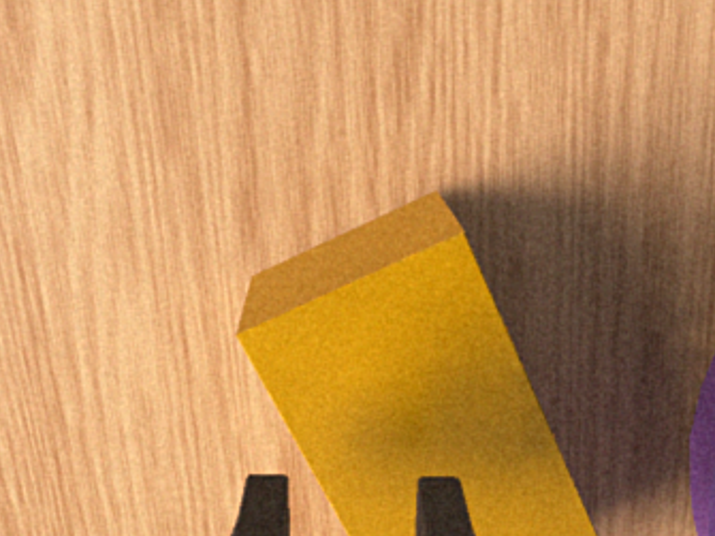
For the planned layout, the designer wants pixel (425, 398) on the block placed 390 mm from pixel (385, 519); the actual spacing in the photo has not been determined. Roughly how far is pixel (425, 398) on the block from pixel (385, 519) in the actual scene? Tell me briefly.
24 mm or so.
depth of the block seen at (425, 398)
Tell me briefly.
The depth is 125 mm.
